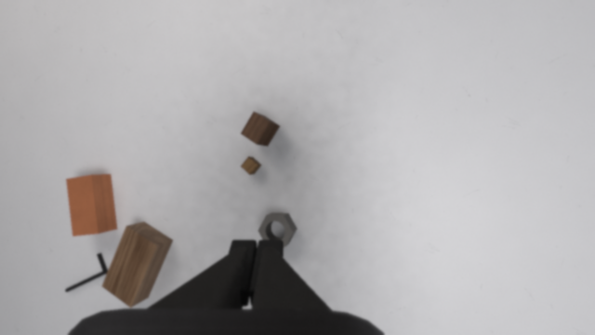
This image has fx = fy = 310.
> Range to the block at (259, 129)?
I'd say 0.354 m.
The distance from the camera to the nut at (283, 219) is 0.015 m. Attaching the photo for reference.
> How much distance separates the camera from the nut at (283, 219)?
It looks closer to 0.365 m, so I'd double-check that 0.015 m.
